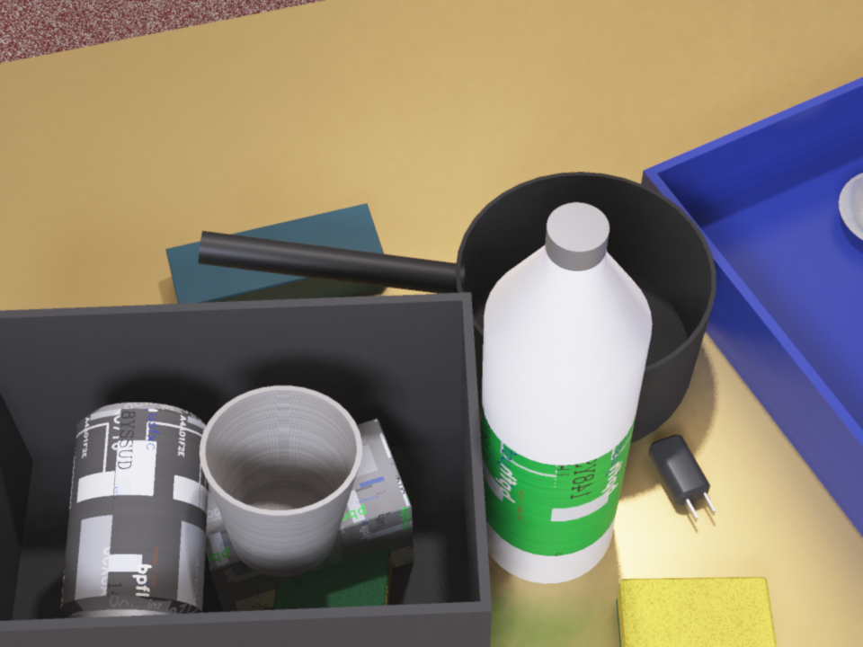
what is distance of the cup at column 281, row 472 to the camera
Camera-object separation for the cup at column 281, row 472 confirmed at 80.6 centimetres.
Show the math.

Distance ~ 80.6 cm (as stated)
So the depth is 80.6 cm.
